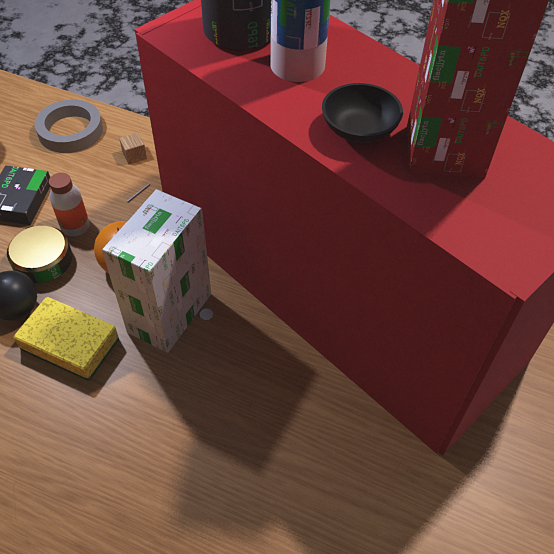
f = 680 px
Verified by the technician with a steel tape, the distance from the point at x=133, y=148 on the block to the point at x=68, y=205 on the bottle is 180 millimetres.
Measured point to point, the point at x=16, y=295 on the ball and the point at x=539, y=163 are 667 millimetres apart.
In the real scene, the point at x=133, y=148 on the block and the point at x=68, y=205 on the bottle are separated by 180 millimetres, point to point.
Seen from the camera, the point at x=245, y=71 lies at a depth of 764 millimetres.
